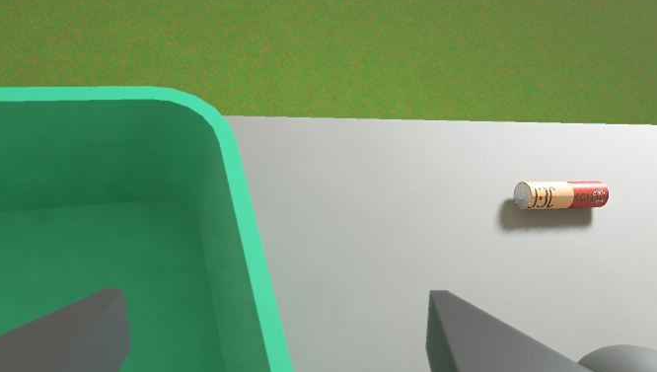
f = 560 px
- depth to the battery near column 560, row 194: 0.367 m
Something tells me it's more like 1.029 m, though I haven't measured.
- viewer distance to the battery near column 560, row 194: 0.367 m
